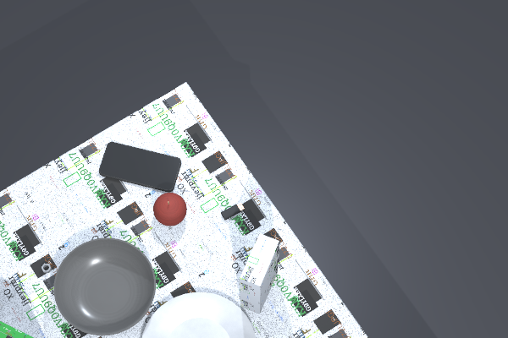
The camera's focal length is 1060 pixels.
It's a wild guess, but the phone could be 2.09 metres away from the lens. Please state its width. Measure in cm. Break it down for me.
Distance from the camera ≈ 204.3 cm
Edge pixels: (136, 183), (144, 149)
Apparent span = √((144 - 136)² + (183 - 149)²) = 35 px
Real span = distance from the camera × apparent span / focal length = 204.3 × 35 / 1060 = 6.7 cm
